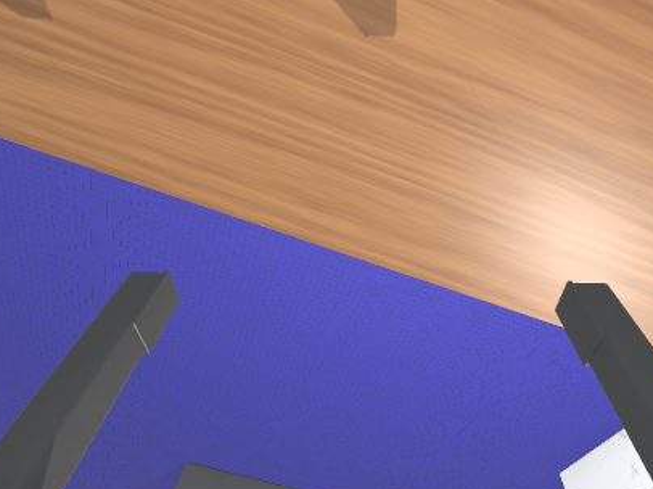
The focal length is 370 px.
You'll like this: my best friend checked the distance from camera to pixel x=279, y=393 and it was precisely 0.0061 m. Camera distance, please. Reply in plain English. 0.0061 m can't be right. It looks like about 1.379 m.
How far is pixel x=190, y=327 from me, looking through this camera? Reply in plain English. Close to 1.227 m.
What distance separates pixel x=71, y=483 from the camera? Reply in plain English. It's about 2.058 m away.
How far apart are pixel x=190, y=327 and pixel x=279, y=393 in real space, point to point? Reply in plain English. Roughly 0.399 m.
